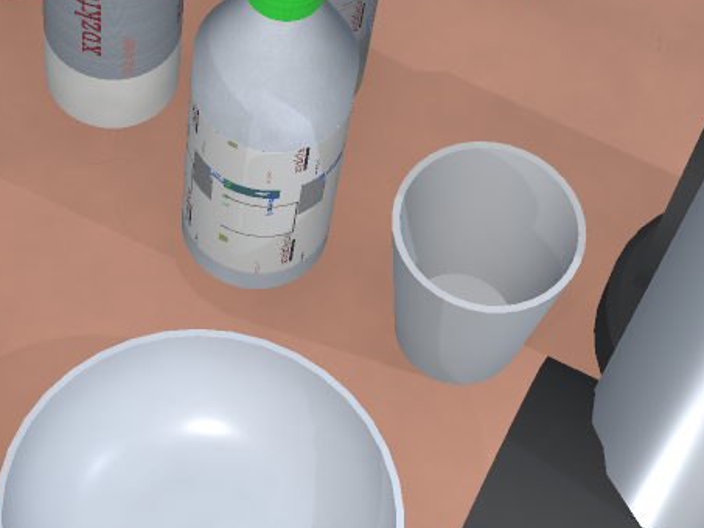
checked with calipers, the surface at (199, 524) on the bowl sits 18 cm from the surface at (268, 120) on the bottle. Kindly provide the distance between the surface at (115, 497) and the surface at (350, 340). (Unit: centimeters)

12.7 cm

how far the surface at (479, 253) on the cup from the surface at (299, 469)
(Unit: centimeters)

12.8 cm

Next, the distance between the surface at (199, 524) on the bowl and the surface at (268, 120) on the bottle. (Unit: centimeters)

18 cm

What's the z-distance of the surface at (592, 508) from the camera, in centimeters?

59.7 cm

